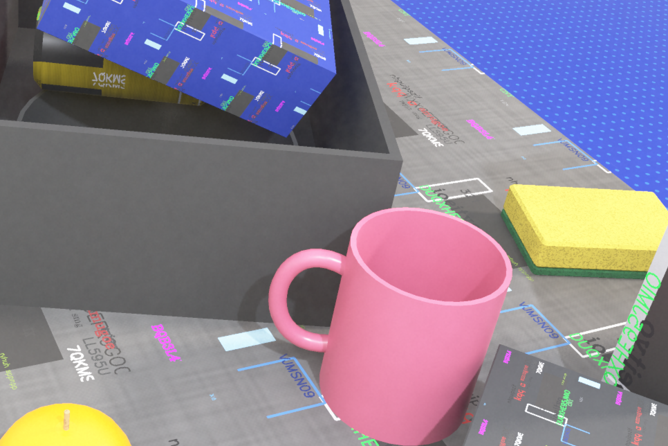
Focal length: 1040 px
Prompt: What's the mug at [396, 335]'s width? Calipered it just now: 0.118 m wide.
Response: 0.118 m.

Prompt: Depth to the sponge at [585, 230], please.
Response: Approximately 0.712 m.

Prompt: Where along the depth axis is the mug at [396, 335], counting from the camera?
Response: Approximately 0.522 m.

